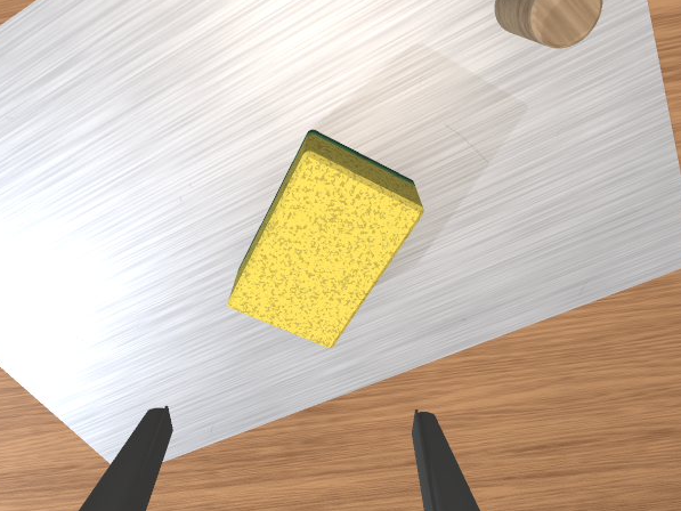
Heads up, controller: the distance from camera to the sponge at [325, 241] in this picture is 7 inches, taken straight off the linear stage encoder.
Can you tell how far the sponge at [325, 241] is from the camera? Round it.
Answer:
7 inches.
